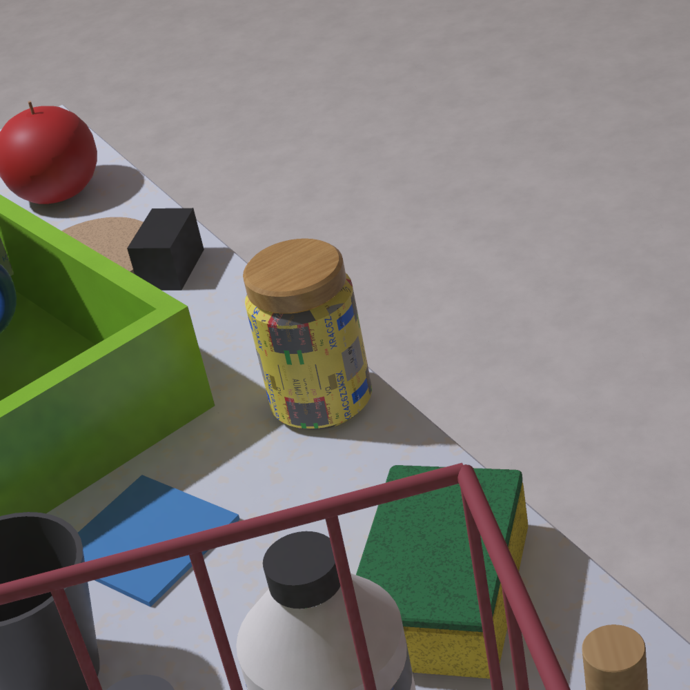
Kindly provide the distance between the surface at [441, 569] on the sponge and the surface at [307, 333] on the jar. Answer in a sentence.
From the surface at [441, 569] on the sponge to the surface at [307, 333] on the jar it is 17.6 cm.
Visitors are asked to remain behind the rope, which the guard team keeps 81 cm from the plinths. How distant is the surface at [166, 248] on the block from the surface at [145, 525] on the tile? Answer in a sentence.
The straight-line distance between the surface at [145, 525] on the tile and the surface at [166, 248] on the block is 24.2 cm.
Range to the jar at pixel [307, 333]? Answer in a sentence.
The distance from the camera to the jar at pixel [307, 333] is 83.3 cm.
